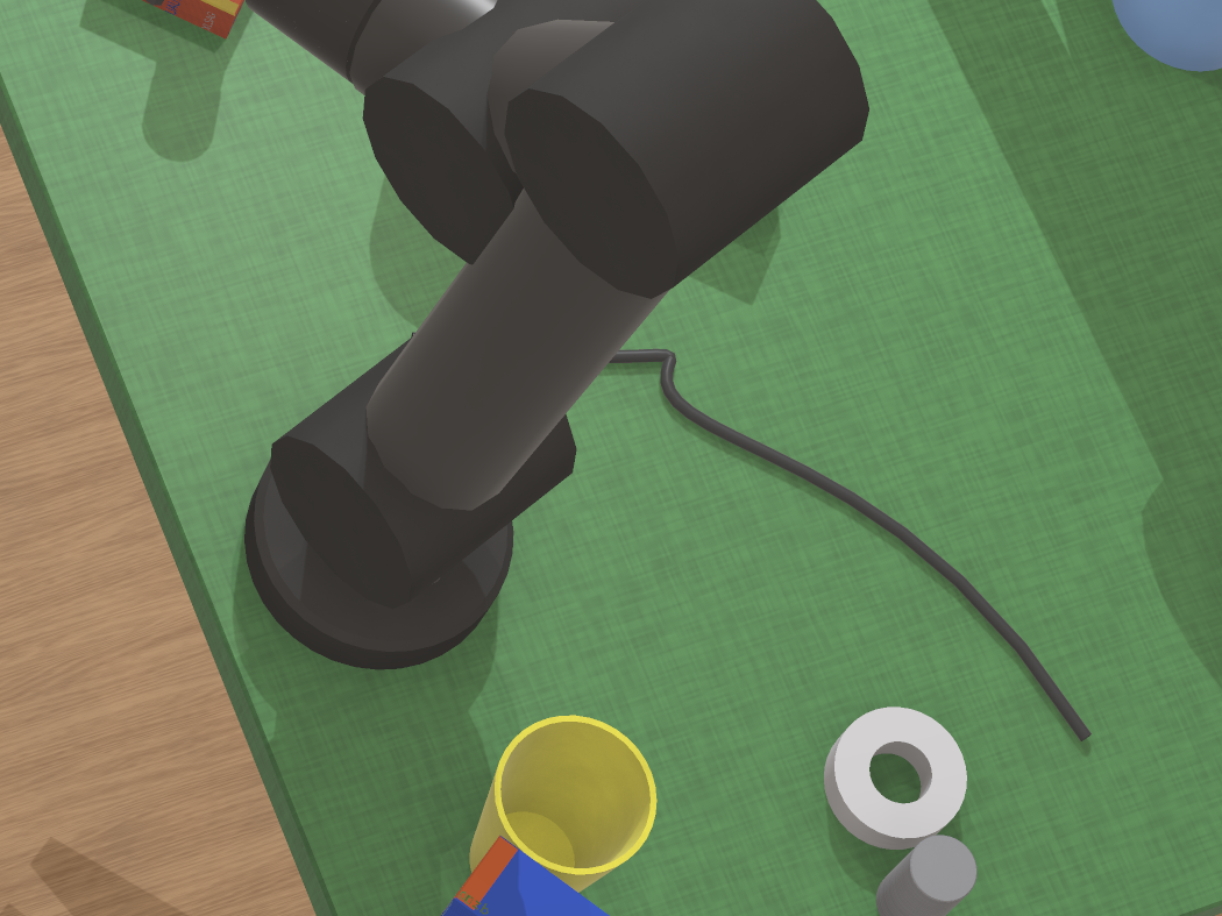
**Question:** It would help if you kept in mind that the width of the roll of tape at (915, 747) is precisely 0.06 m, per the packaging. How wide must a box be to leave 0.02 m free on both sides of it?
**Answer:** That comes to 0.1 m.

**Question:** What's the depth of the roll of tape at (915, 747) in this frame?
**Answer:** The camera is 2.33 m from the roll of tape at (915, 747).

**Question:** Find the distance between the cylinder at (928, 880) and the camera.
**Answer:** Depth: 2.26 m.

